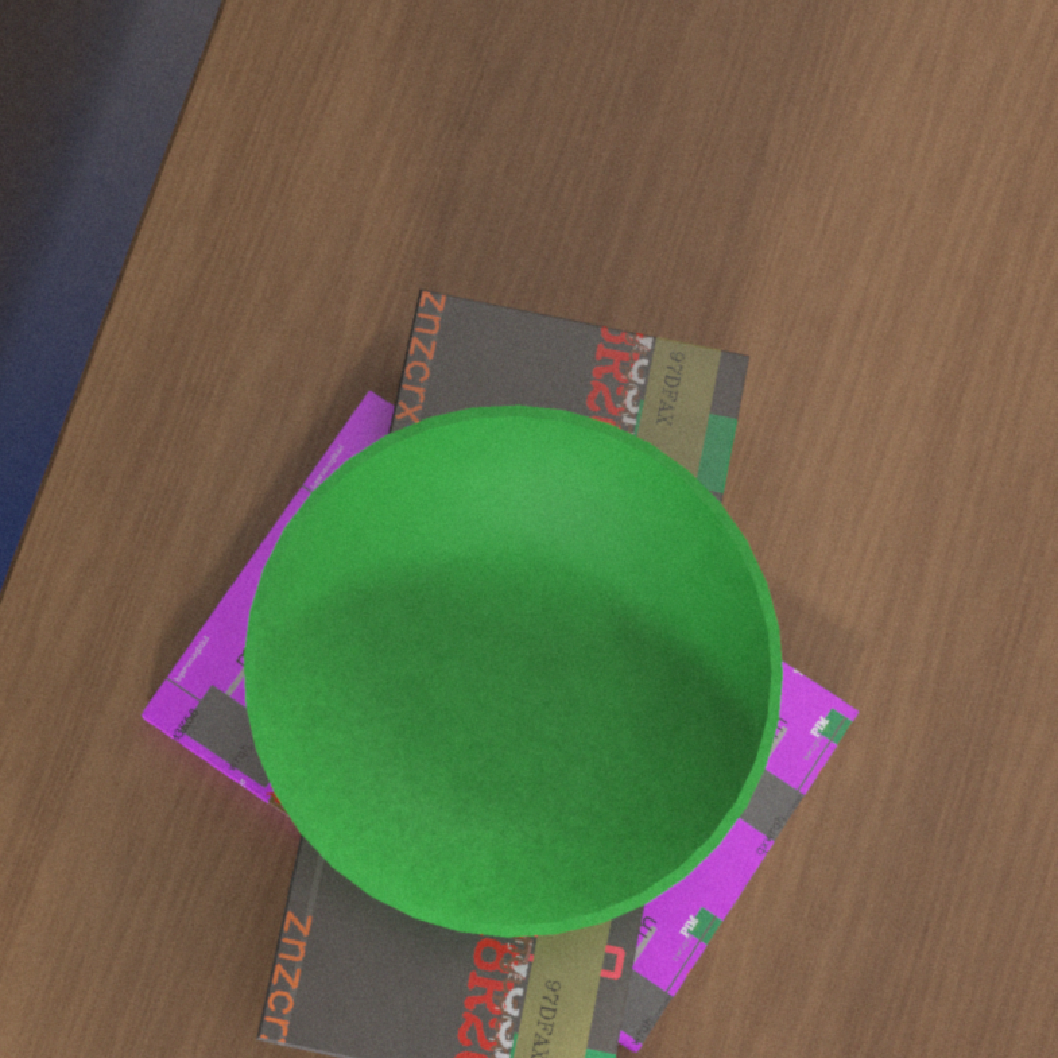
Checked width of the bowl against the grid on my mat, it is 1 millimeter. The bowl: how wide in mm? It looks closer to 137 millimeters, so I'd double-check that 1 millimeter.
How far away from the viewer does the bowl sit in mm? 608 millimeters or so.
